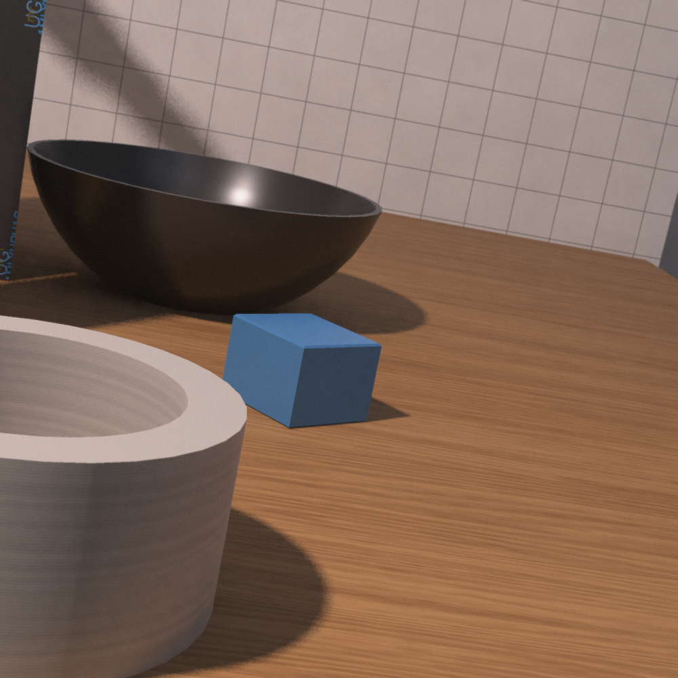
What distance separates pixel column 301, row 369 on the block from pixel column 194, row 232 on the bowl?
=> roughly 12 cm
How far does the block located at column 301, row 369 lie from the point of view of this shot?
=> Estimated at 43.6 cm.
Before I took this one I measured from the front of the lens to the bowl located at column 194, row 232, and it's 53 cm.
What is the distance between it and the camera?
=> 53 cm, going by the figure you gave.
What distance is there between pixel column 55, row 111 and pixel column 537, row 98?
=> It comes to 39 cm.
